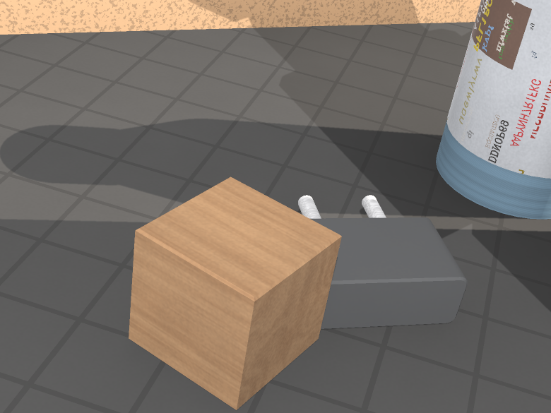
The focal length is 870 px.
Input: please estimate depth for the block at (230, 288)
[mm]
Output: 172
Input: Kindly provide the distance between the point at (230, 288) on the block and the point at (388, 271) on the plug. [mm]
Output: 53
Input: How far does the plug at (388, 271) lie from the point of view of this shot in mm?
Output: 211
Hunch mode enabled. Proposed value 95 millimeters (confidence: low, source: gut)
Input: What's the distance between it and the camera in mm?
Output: 211
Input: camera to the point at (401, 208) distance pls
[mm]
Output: 264
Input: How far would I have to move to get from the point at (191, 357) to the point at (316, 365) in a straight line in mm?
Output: 31
